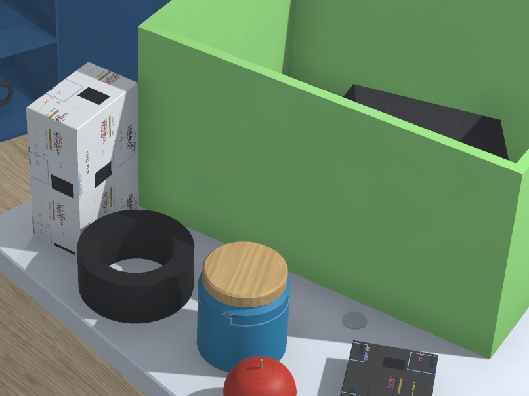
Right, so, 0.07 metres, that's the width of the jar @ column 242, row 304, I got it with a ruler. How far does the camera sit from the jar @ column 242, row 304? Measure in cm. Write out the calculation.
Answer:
Real size ~ 7.0 cm, as given
Edges: (197, 305), (288, 308)
Size in the image = sqrt((288 - 197)**2 + (308 - 305)**2) = 91 px
Focal length ~ 1670 px
Depth = focal length * real size / size in the image = 1670 * 7.0 / 91 = 128.5 cm
